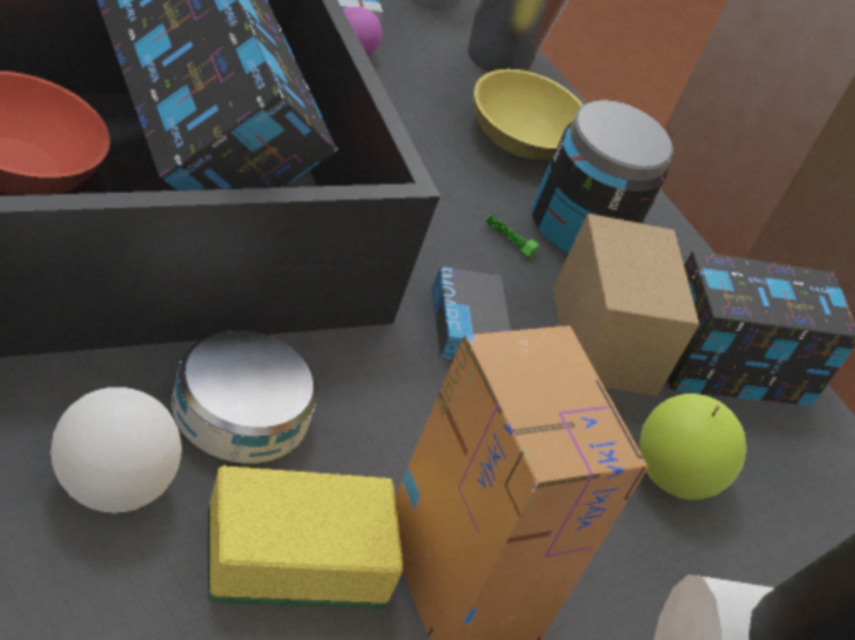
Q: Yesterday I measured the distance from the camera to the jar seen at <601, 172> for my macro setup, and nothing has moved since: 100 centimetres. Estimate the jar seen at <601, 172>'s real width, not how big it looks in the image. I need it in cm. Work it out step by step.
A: Depth = 100.0 cm (as stated)
Opposite edges: (552, 156), (650, 205)
Span in pixels = sqrt((650 - 552)^2 + (205 - 156)^2) = 110 px
Focal length ≈ 1360 px
Physical span = depth * span in pixels / focal length = 100.0 * 110 / 1360 = 8.1 cm
